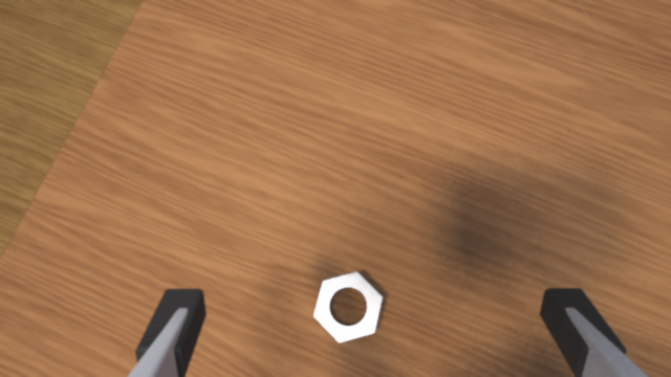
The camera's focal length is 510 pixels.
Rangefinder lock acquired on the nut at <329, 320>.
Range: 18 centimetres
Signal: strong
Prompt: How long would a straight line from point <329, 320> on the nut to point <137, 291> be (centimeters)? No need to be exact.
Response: 8

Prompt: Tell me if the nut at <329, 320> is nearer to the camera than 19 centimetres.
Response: Yes.

